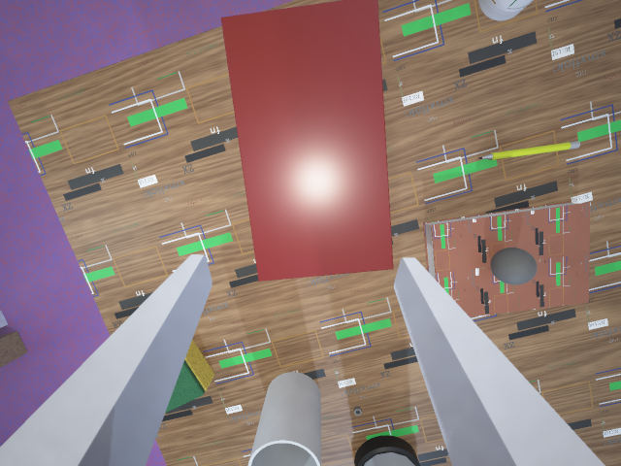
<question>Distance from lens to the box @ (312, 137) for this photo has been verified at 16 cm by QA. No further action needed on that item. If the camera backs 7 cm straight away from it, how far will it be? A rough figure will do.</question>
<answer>23 cm.</answer>
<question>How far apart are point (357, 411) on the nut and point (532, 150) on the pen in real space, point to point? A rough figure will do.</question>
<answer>28 cm.</answer>
